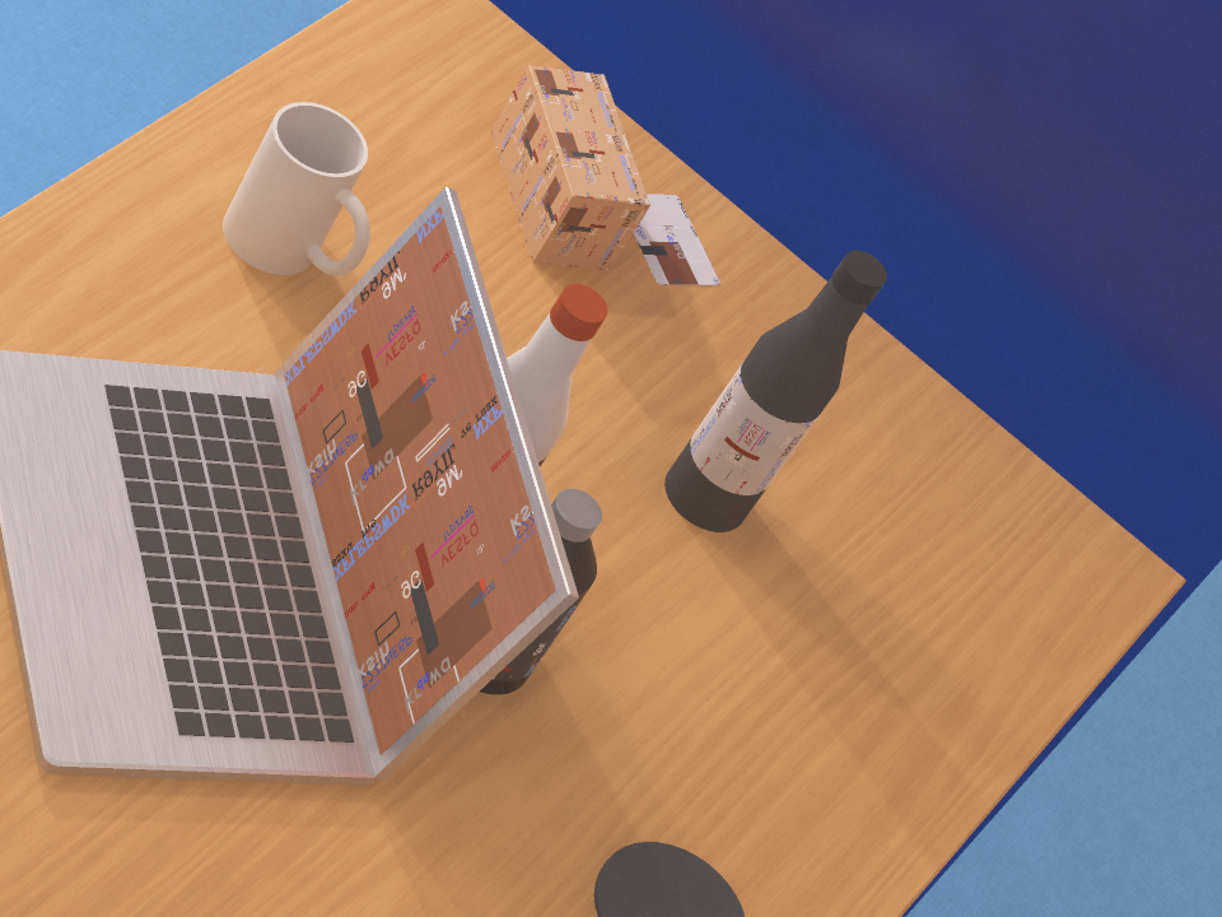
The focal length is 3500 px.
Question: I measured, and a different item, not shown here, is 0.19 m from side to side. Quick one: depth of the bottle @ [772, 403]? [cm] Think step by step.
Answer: True span ≈ 5.9 cm
Endpoints: (743, 363), (819, 415)
Span in the image = √((819 - 743)² + (415 - 363)²) = 92 px
Distance = focal length · true span / span in the image = 3500 · 5.9 / 92 = 224.5 cm
